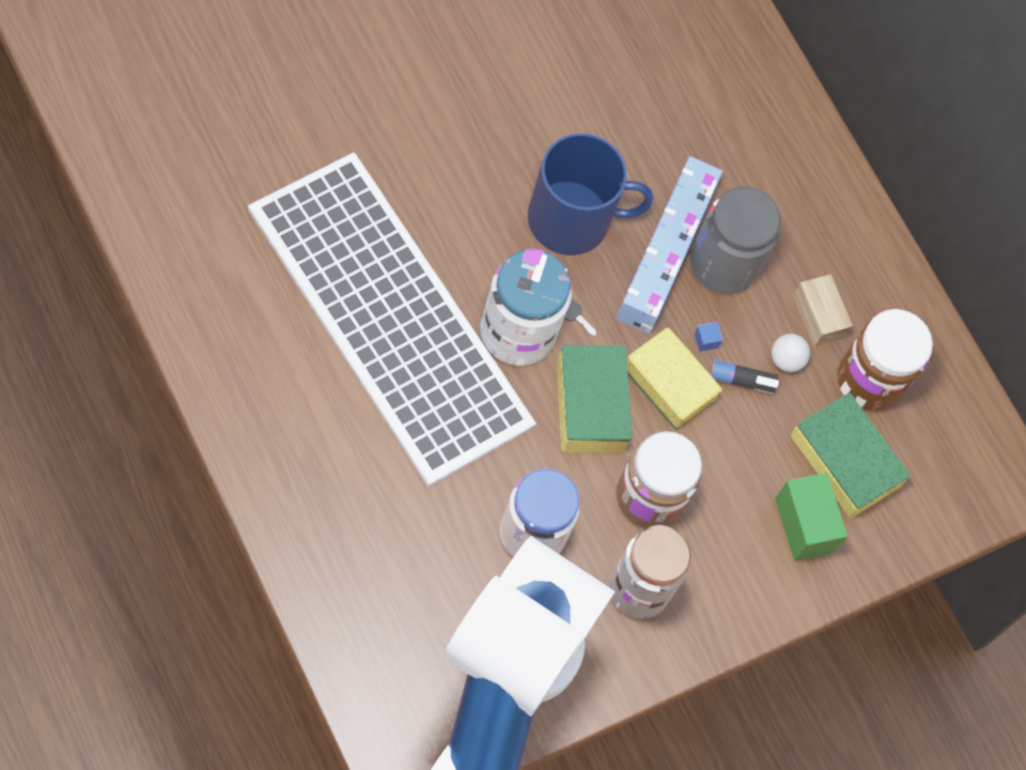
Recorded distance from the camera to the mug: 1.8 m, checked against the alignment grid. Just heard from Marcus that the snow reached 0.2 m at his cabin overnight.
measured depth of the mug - 1.8 m
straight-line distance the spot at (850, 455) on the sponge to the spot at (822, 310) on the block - 0.12 m
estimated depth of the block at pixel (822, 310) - 1.76 m
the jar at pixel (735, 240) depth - 1.7 m
